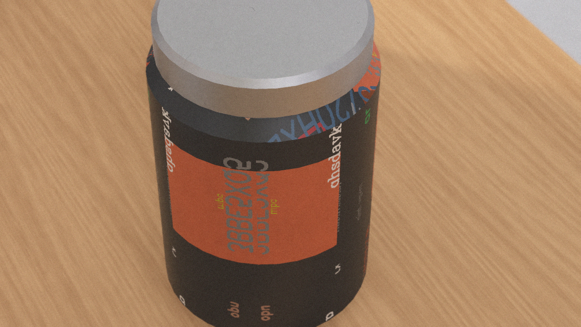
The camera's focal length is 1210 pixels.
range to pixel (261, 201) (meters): 0.369
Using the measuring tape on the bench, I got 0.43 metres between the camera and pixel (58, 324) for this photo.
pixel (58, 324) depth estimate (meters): 0.43
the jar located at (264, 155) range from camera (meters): 0.358
